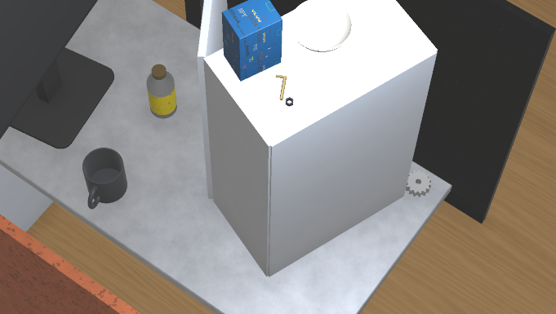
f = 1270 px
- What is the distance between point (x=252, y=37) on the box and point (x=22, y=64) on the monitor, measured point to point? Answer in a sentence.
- My estimate is 0.65 metres.
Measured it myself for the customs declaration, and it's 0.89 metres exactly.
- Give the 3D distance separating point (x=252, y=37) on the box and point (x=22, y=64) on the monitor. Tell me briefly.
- Straight line: 0.89 metres.
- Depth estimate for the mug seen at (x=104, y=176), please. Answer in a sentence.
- It's 3.59 metres away.
